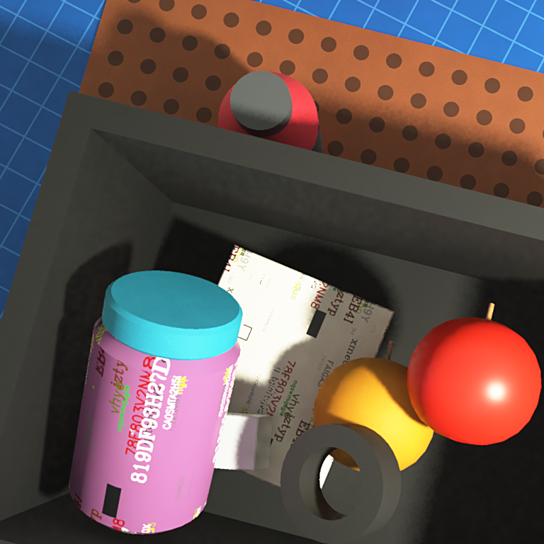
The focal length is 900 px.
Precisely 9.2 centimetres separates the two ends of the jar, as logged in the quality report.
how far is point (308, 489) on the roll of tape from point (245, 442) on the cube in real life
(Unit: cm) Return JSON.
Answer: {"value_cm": 3.7}
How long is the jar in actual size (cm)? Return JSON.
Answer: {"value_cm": 9.2}
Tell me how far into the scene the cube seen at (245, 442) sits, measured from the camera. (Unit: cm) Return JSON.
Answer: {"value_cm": 34.7}
